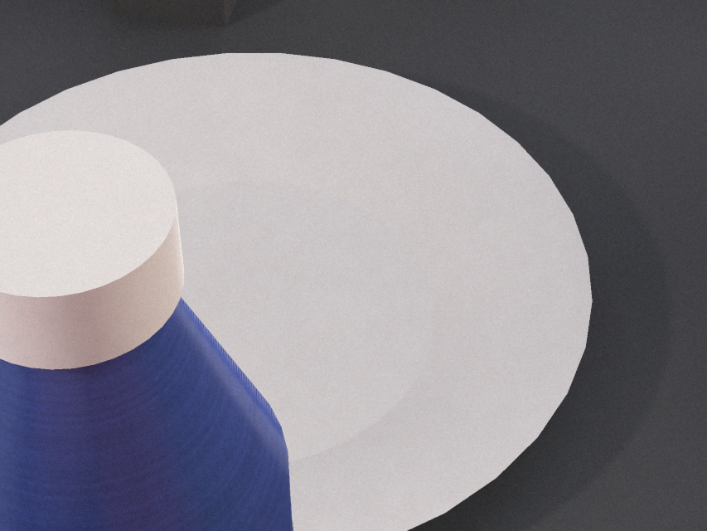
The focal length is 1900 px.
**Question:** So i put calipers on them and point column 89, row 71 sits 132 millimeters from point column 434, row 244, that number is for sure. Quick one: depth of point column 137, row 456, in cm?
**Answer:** 27.2 cm

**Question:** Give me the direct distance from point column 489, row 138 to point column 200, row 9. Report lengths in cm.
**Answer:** 11.4 cm

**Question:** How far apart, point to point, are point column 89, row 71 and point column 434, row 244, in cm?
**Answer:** 13.2 cm

